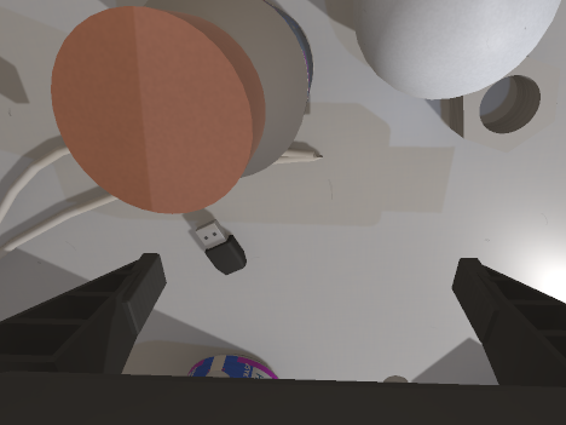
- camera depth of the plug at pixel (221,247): 0.176 m.
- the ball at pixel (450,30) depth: 0.084 m.
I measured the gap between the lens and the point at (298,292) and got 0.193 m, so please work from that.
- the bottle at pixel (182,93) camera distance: 0.048 m.
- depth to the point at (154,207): 0.057 m.
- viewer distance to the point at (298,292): 0.193 m.
